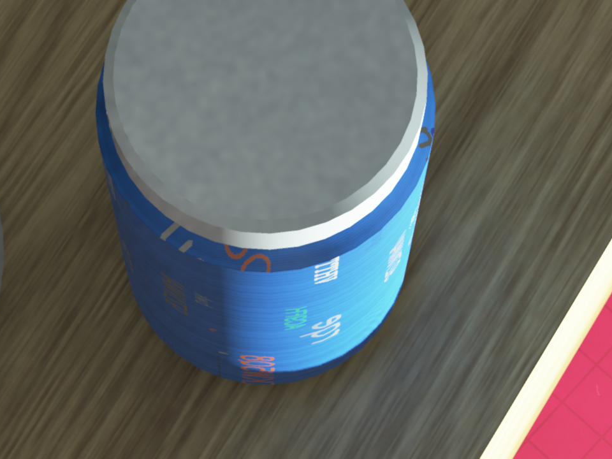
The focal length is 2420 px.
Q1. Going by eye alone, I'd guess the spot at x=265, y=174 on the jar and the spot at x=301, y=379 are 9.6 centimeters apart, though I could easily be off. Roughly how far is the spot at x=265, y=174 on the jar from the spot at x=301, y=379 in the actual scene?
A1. Around 12.1 centimeters, point to point.

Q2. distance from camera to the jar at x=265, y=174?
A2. Maybe 45.1 centimeters.

